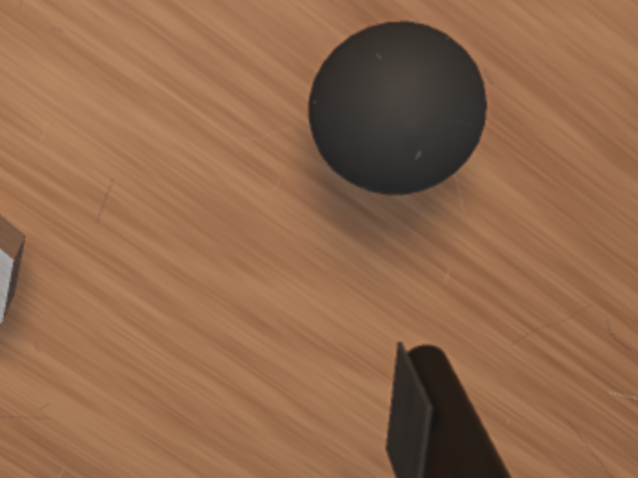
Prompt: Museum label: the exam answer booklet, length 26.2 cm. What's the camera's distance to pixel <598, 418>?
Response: Approximately 28.8 cm

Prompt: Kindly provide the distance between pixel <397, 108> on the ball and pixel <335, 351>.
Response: Approximately 8.9 cm

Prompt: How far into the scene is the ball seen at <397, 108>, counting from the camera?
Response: Approximately 20.7 cm

